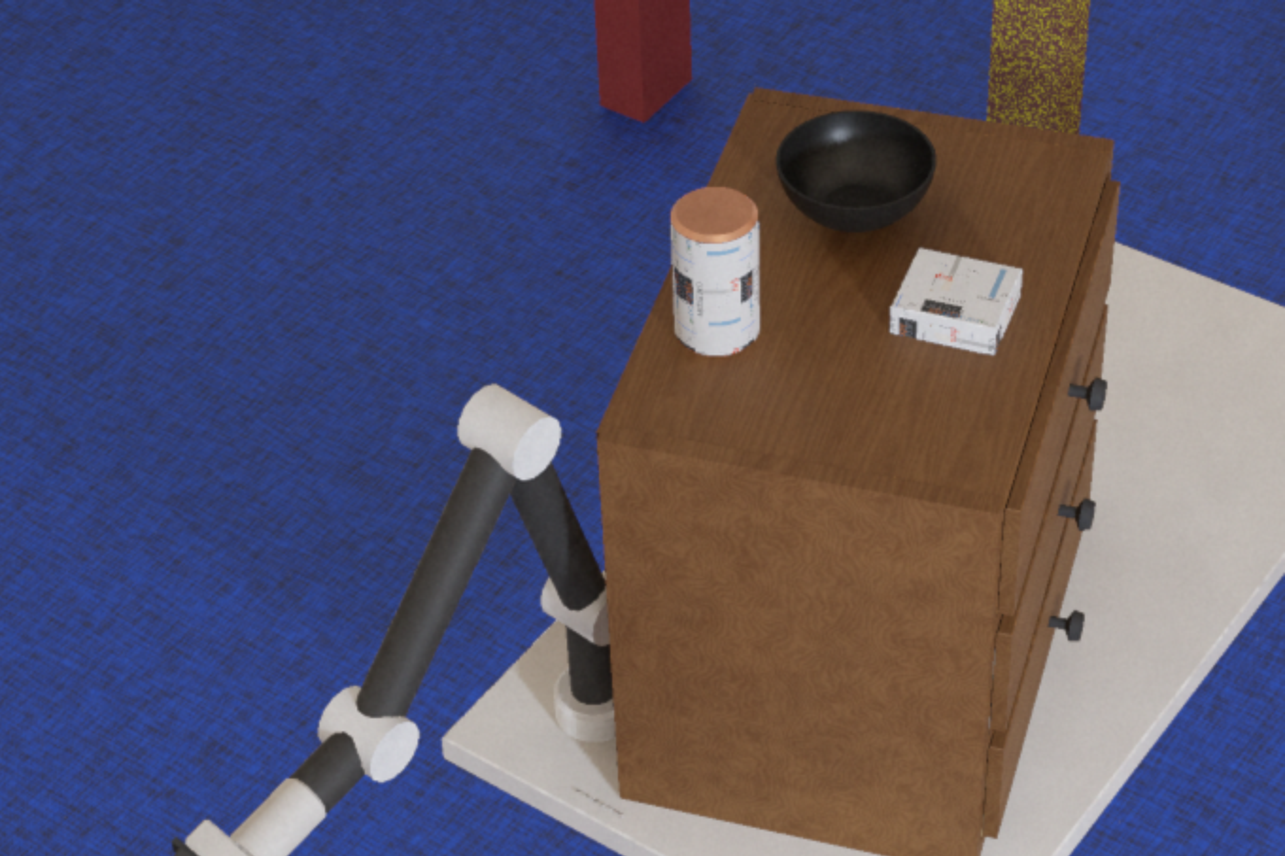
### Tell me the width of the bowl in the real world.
0.13 m

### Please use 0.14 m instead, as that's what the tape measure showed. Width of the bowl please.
It's 0.14 m.

